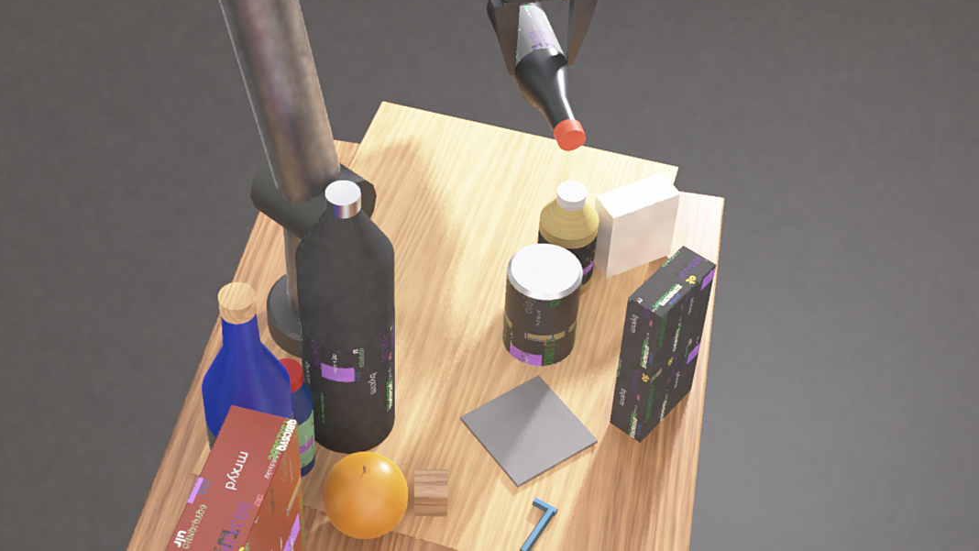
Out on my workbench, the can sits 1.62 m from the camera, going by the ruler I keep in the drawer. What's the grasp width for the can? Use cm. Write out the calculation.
Depth = 162.0 cm (as stated)
Opposite edges: (505, 301), (577, 308)
Size in the image = √((577 − 505)² + (308 − 301)²) = 72 px
Focal length ≈ 1610 px
Physical size = depth × size in the image / focal length = 162.0 × 72 / 1610 = 7.2 cm
